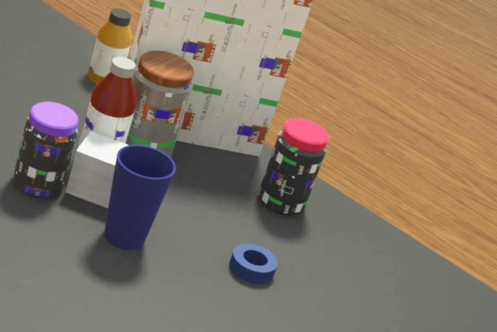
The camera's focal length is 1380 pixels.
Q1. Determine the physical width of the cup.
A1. roughly 0.06 m

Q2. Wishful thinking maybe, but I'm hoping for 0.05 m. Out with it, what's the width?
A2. roughly 0.06 m

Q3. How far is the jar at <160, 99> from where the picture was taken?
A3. roughly 1.79 m

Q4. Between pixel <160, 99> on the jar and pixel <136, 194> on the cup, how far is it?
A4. roughly 0.2 m

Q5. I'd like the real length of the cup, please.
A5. roughly 0.13 m

